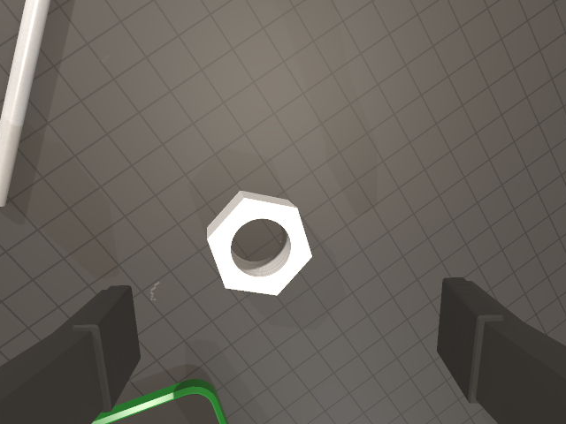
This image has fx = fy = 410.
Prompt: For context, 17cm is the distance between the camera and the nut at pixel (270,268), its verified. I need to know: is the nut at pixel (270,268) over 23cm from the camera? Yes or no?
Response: No

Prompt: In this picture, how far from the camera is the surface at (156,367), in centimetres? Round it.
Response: 18

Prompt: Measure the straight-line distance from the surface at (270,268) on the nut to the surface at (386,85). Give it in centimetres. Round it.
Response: 9

